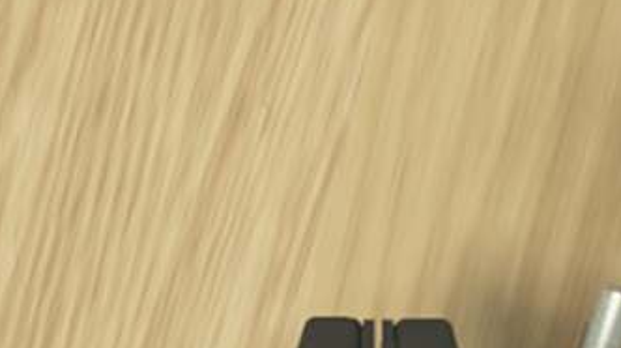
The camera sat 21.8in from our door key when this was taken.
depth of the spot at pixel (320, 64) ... 8.9in
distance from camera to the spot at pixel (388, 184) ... 8.8in
